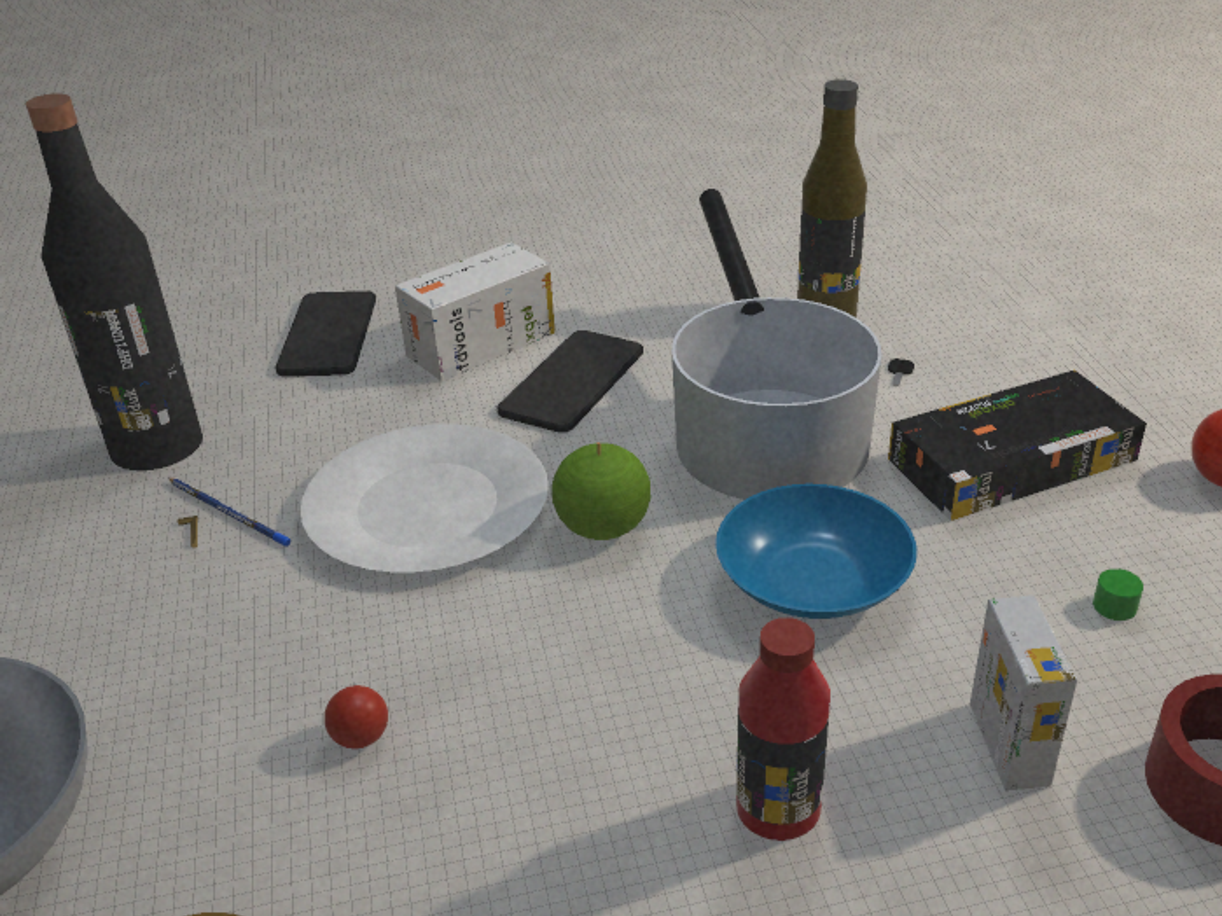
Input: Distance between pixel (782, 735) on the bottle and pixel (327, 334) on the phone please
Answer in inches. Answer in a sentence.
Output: Pixel (782, 735) on the bottle and pixel (327, 334) on the phone are 28.1 inches apart.
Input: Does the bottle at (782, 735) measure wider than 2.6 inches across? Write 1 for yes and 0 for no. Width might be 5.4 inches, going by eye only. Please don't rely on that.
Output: 0
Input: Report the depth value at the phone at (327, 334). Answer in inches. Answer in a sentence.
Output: The phone at (327, 334) is at a depth of 48.4 inches.
